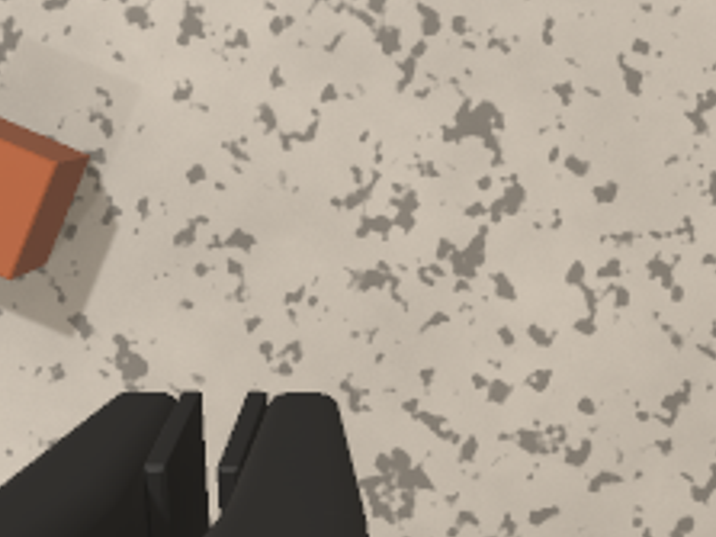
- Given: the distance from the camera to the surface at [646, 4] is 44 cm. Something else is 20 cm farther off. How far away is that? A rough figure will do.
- 64 cm
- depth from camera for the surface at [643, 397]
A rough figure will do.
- approx. 46 cm
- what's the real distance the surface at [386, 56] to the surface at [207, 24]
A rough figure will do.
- approx. 6 cm
